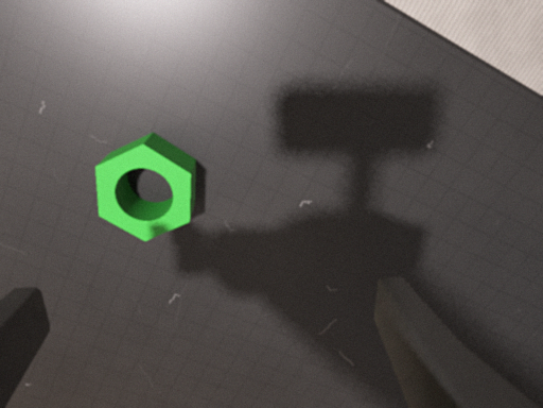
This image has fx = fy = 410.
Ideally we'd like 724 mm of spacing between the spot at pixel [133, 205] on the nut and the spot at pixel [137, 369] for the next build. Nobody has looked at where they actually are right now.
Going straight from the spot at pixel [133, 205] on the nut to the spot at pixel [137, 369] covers 110 mm.
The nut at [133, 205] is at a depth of 187 mm.
